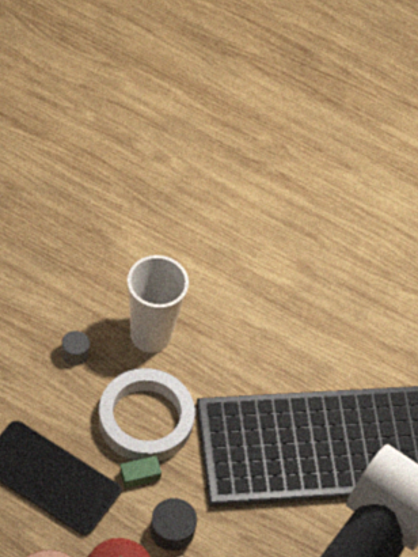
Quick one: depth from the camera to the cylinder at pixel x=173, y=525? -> 1.8 m
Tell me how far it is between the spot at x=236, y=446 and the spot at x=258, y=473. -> 0.04 m
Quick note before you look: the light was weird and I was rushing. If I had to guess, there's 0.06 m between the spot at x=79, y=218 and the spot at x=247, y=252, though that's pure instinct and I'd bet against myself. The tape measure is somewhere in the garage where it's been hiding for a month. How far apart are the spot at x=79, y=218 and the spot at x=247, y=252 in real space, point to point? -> 0.2 m
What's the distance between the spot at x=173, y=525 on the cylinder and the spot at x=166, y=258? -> 0.29 m
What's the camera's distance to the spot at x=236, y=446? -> 1.88 m
